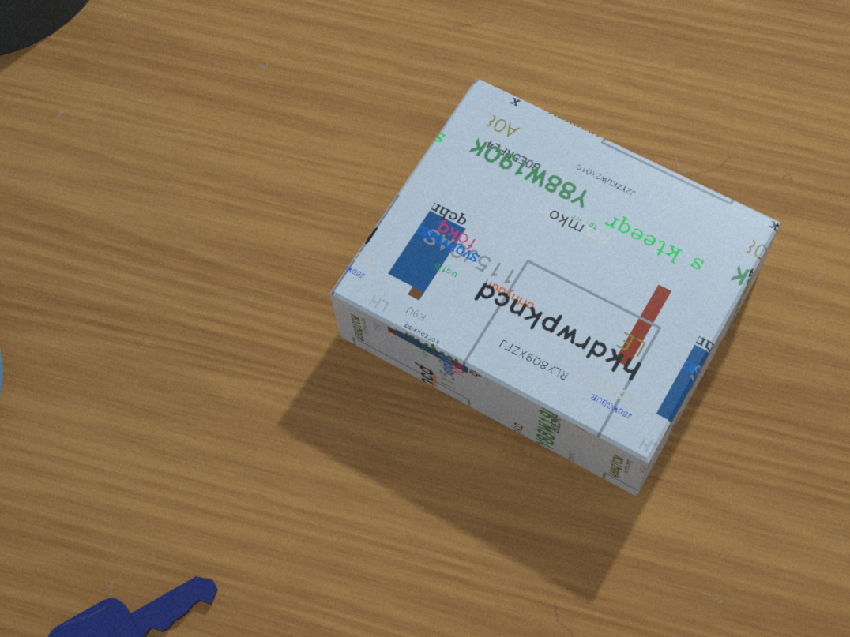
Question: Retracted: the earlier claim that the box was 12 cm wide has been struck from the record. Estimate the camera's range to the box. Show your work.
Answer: Actual size ≈ 8.6 cm
Edge pixels: (398, 192), (710, 360)
Size in the image = √((710 - 398)² + (360 - 192)²) = 354 px
Focal length ≈ 1320 px
Depth = focal length · actual size / size in the image = 1320 · 8.6 / 354 = 32.1 cm
